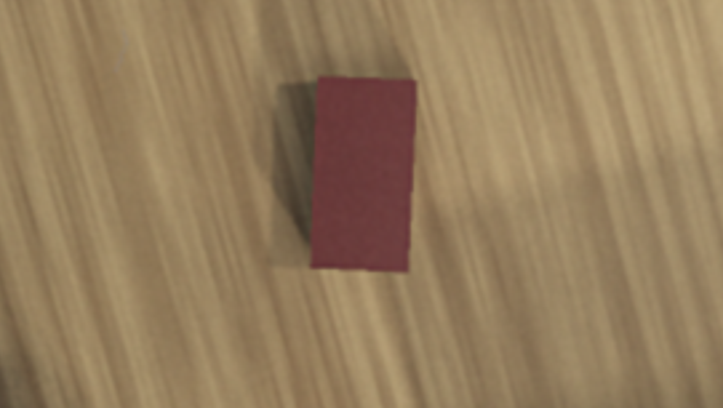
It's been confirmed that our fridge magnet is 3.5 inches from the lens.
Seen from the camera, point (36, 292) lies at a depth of 9.6 inches.
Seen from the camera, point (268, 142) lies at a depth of 9.4 inches.
